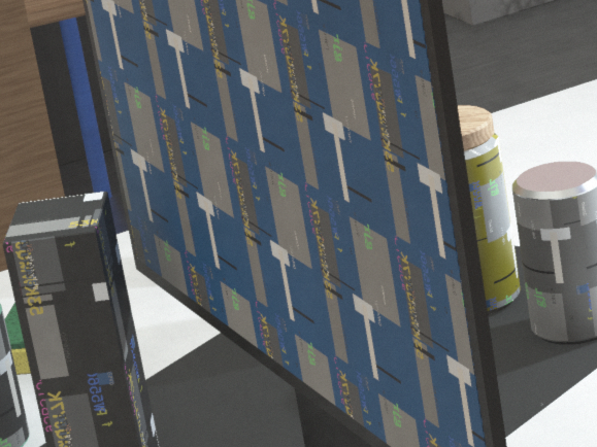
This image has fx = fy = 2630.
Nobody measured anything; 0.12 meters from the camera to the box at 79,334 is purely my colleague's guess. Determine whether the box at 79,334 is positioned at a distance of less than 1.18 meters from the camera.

nope

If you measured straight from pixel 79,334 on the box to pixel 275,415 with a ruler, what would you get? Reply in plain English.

In the real scene, pixel 79,334 on the box and pixel 275,415 are separated by 0.2 meters, point to point.

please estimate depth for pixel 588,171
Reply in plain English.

The z-distance from the camera to pixel 588,171 is 1.9 meters.

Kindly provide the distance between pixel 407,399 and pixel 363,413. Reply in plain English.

A string stretched from pixel 407,399 to pixel 363,413 would measure 0.07 meters.

